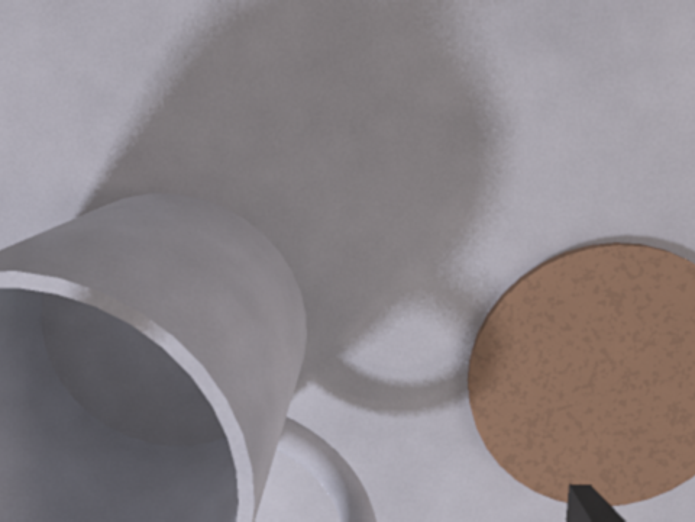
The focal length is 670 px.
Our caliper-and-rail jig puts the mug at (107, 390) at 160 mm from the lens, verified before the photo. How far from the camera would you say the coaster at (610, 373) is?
152 mm
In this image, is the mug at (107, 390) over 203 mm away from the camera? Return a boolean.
false
